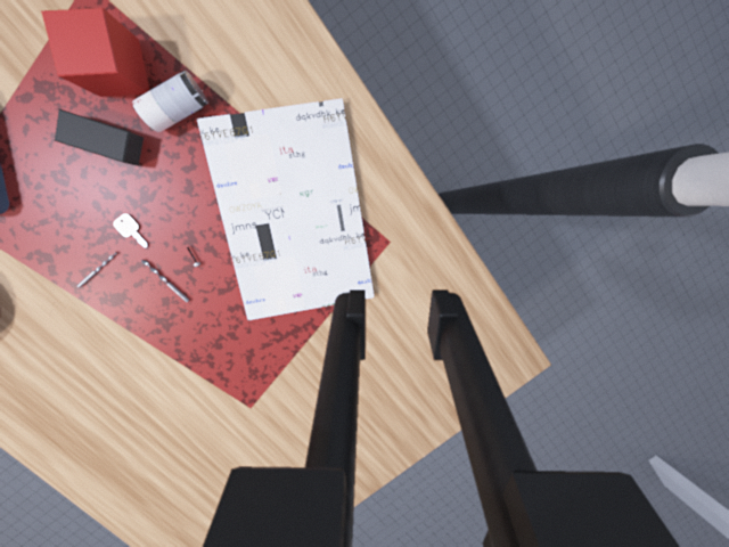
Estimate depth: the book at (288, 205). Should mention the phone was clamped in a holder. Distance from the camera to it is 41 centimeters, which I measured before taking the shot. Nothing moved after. 41 centimeters
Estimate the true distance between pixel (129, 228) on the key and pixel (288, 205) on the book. ~21 centimeters
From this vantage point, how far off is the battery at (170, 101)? ~35 centimeters
